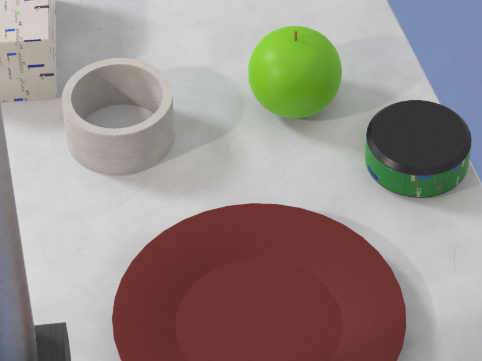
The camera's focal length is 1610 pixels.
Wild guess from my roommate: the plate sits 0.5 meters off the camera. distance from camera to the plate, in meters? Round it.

1.2 meters from the camera.

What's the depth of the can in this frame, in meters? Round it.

It's 1.3 meters away.

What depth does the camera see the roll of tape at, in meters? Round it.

Estimated at 1.4 meters.

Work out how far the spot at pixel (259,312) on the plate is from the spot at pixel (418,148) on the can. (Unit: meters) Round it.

It's about 0.2 meters.

